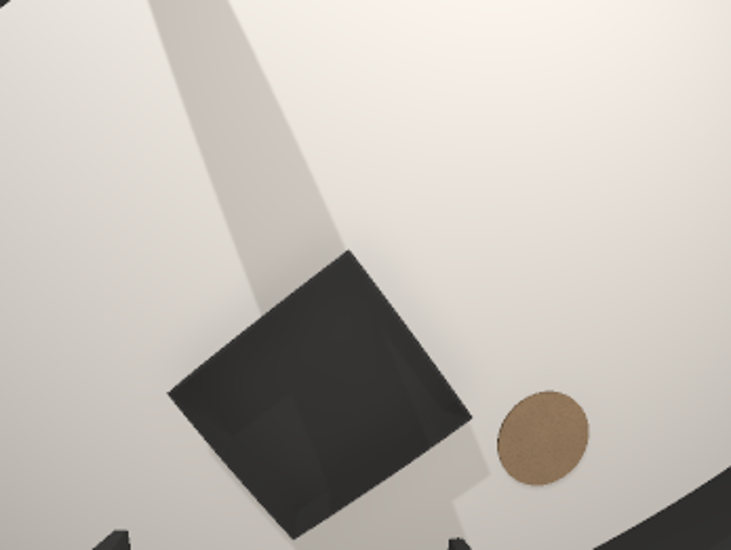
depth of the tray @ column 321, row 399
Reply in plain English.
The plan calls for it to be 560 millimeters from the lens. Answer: The distance from the camera to the tray @ column 321, row 399 is 413 millimeters.
